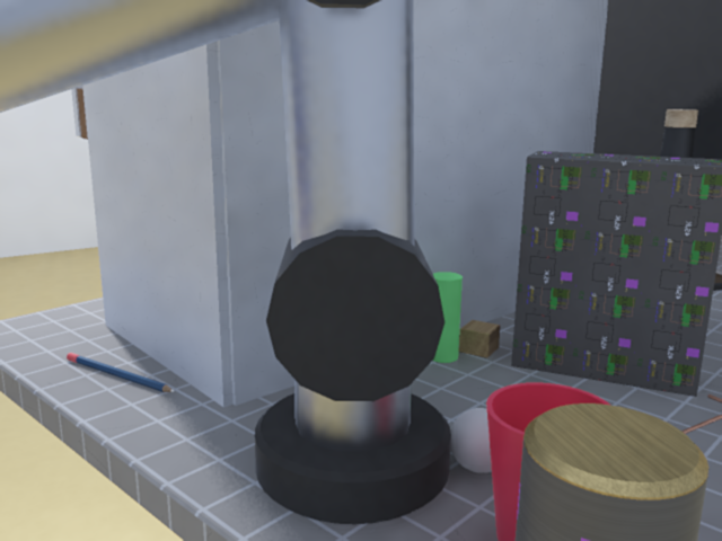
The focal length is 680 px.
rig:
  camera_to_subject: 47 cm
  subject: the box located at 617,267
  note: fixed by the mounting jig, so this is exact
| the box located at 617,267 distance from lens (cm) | 47 |
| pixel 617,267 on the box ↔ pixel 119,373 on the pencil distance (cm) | 36 |
